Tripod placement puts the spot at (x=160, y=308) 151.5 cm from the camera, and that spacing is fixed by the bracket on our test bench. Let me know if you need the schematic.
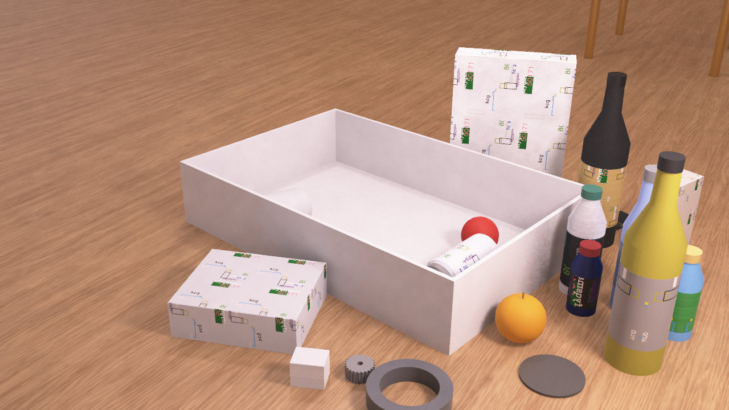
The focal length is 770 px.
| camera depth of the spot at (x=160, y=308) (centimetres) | 151.5 |
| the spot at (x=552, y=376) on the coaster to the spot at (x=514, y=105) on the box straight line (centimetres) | 74.3 |
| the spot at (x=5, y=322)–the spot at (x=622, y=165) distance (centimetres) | 130.3 |
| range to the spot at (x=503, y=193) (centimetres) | 183.1 |
